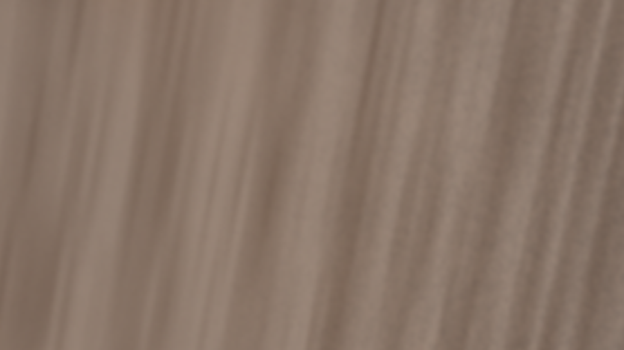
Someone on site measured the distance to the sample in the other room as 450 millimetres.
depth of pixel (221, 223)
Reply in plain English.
The scene depth at pixel (221, 223) is 200 millimetres.
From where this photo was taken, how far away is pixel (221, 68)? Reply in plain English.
In camera coordinates, pixel (221, 68) has a depth of 196 millimetres.
